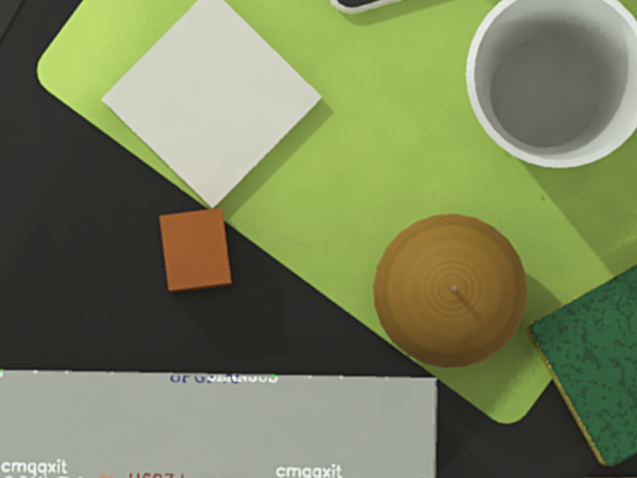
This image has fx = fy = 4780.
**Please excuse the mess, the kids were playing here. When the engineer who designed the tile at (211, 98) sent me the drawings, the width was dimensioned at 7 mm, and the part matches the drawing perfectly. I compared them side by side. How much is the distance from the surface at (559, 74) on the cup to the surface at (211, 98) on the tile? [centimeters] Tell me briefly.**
roughly 15 cm

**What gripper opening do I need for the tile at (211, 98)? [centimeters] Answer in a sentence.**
About 7 cm, going by the photo. Is 7 mm a typo?

